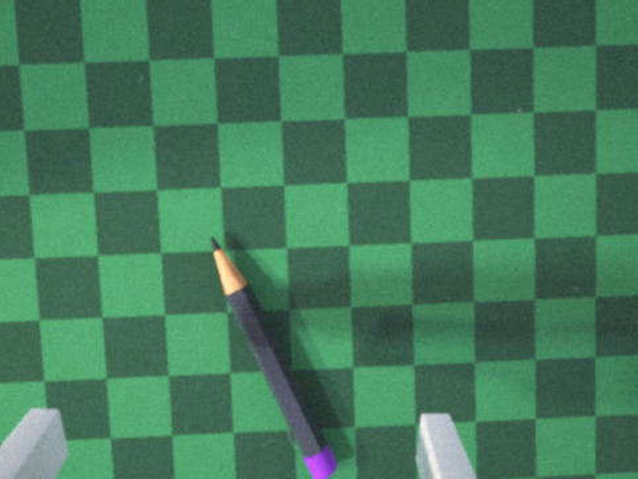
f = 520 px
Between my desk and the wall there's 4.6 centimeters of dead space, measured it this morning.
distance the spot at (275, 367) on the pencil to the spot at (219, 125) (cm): 9.2
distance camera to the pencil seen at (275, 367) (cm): 19.1
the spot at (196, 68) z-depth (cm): 19.2
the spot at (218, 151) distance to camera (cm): 19.5
